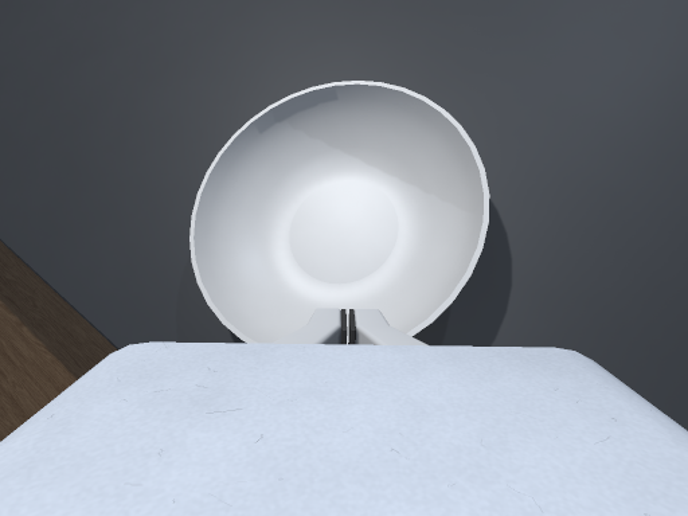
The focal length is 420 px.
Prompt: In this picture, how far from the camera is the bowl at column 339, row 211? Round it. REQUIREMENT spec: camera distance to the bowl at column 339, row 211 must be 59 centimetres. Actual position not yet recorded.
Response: 30 centimetres

